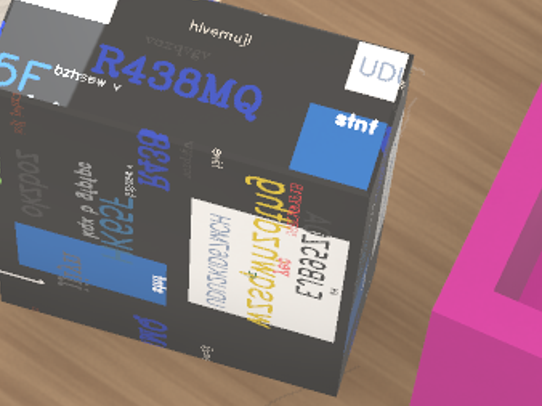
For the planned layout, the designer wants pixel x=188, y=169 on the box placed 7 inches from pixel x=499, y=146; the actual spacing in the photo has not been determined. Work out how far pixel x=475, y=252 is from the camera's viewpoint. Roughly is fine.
16 inches
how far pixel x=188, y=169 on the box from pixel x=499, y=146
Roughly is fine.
4 inches
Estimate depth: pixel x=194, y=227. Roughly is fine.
17 inches
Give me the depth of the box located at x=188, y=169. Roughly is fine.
16 inches
